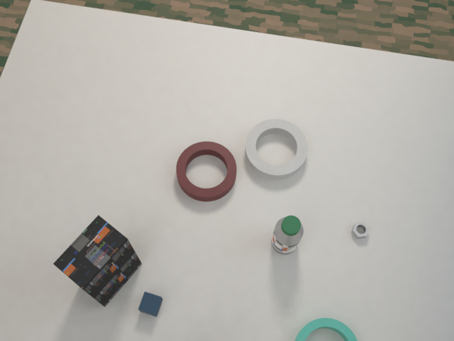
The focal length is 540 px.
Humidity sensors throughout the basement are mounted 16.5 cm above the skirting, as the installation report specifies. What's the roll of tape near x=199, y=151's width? Around 10.7 cm across.
